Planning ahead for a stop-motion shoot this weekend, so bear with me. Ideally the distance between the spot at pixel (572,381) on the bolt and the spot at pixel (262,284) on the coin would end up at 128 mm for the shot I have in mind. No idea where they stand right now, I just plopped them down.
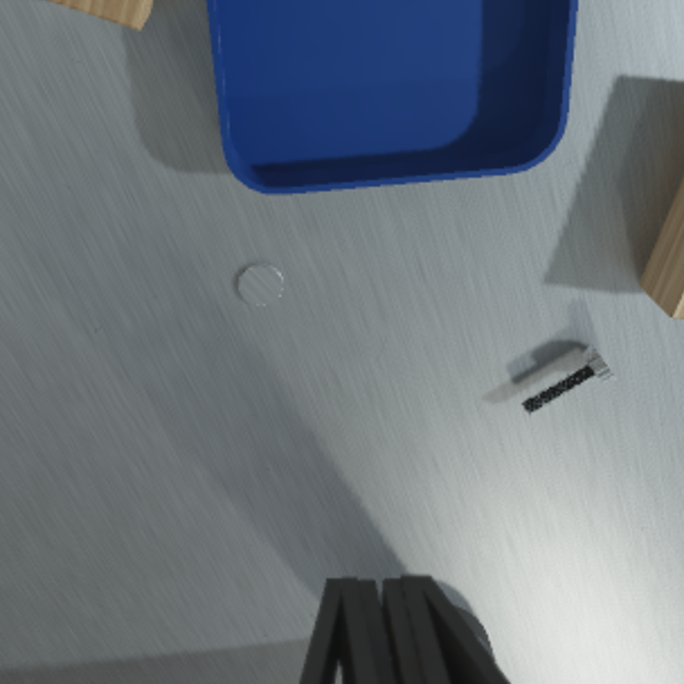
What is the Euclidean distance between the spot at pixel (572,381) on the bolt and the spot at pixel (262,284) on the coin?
approximately 159 mm
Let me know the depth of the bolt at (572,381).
approximately 417 mm
